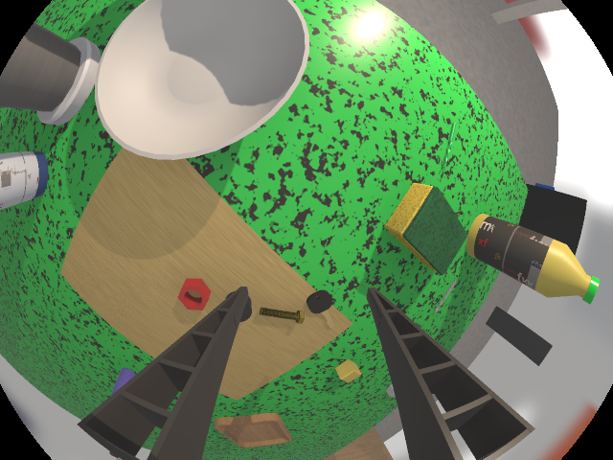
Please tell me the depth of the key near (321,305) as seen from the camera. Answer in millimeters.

206 mm

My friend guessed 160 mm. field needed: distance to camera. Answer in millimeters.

206 mm

